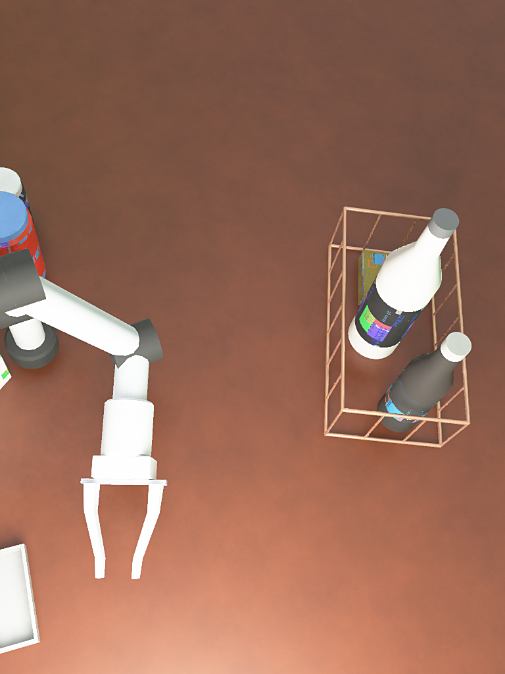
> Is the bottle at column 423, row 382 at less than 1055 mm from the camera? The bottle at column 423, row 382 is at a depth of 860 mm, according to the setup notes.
Yes
